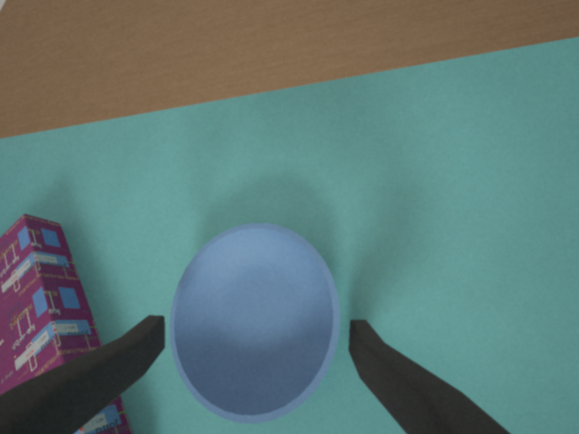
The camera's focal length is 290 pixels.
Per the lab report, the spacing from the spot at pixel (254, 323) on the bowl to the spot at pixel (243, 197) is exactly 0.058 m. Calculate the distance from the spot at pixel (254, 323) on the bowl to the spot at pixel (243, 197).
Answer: 0.058 m
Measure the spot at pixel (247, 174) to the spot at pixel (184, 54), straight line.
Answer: 1.539 m
